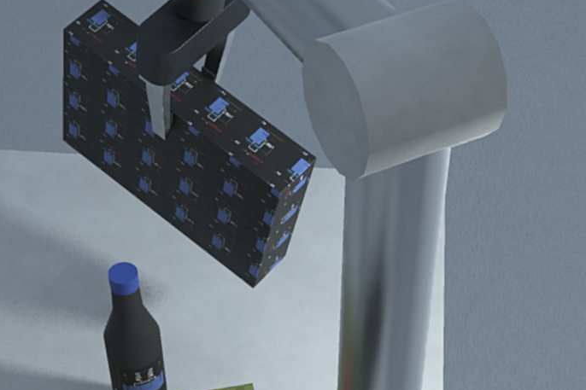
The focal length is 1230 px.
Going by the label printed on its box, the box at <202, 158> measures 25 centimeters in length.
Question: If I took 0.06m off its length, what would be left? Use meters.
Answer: 0.19m

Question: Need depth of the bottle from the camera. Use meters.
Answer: Approximately 1.07m

